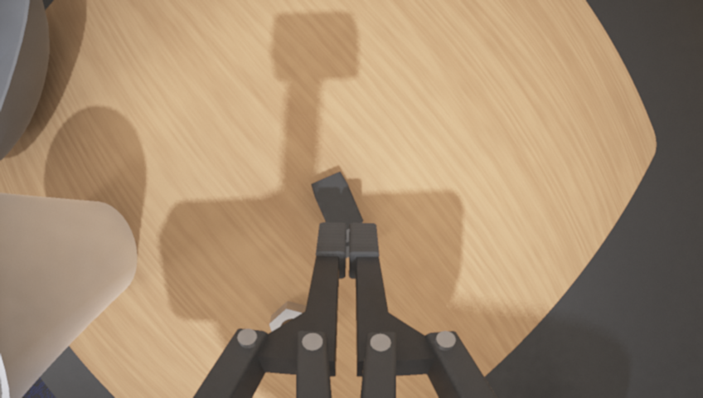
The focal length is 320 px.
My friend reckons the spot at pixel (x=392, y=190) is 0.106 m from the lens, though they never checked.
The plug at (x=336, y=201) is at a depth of 0.133 m.
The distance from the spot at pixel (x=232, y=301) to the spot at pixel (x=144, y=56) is 0.129 m.
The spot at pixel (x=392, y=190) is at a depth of 0.145 m.
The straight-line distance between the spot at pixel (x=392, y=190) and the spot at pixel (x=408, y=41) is 0.075 m.
